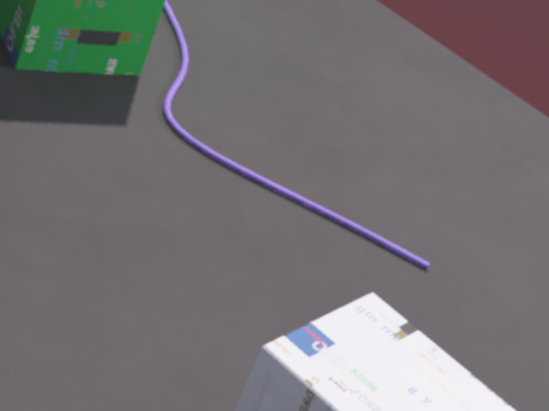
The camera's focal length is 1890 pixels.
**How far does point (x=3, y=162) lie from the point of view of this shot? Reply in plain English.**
Seen from the camera, point (x=3, y=162) lies at a depth of 84.8 cm.

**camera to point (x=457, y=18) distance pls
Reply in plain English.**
The depth of point (x=457, y=18) is 313.2 cm.

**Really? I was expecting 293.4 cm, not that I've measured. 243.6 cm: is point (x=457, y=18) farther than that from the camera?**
yes

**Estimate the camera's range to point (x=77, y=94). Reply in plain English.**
The depth of point (x=77, y=94) is 91 cm.

